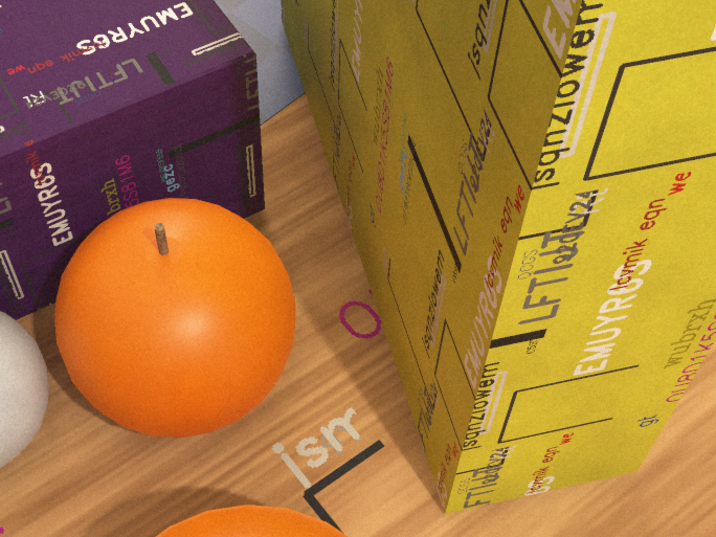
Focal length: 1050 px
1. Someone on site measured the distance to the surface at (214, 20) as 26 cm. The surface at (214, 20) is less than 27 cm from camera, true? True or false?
true
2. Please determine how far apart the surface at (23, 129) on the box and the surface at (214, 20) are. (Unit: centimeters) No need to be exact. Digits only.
6
